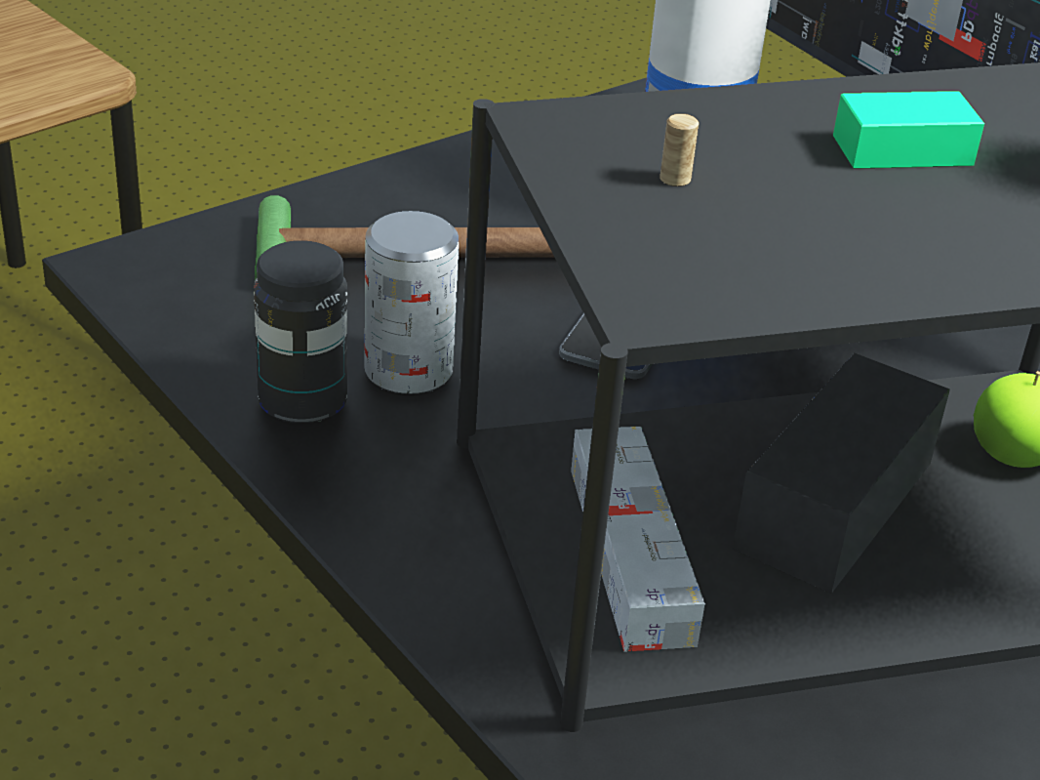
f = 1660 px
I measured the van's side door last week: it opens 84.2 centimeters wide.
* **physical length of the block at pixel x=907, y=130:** 8.3 centimeters
